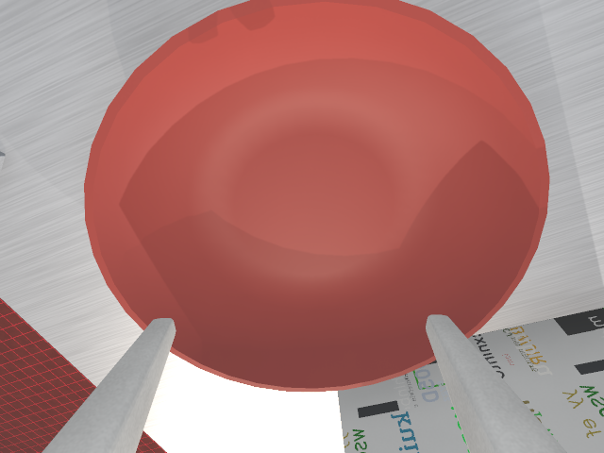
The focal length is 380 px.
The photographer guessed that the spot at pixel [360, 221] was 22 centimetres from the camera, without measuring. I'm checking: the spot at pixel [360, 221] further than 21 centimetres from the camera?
No.

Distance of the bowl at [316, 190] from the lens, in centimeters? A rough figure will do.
~16 centimetres.

